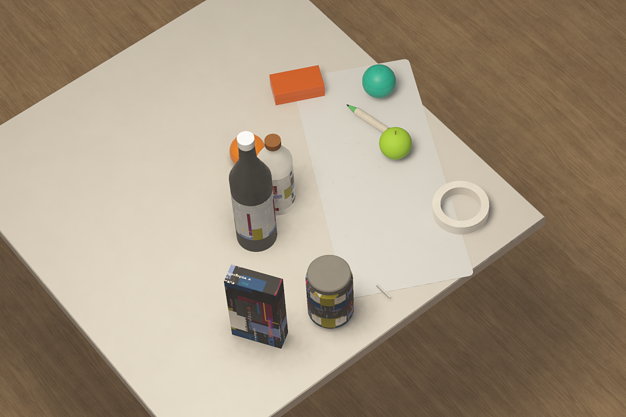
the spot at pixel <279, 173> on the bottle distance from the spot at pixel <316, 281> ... 24 centimetres.
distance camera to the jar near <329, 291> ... 280 centimetres.
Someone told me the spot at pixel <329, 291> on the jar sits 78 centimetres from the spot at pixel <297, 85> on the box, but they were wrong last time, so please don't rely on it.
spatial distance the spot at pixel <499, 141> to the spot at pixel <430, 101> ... 20 centimetres.
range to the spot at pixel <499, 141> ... 387 centimetres.
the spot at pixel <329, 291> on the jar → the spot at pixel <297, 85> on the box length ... 54 centimetres.
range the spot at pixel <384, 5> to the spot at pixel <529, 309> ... 96 centimetres.
